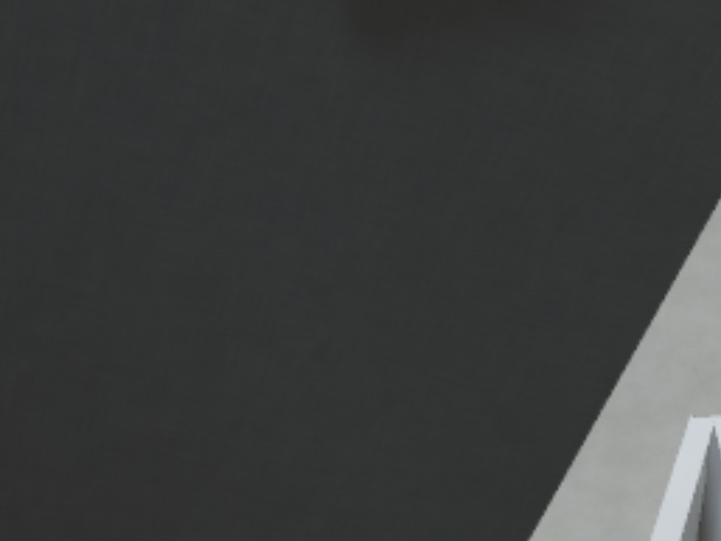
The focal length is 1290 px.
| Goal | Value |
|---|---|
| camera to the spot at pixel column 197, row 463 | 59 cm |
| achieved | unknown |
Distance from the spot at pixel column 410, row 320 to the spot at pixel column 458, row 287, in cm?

About 2.1 cm

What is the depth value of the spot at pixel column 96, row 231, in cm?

About 40.4 cm

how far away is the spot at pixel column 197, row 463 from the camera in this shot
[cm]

About 46.7 cm

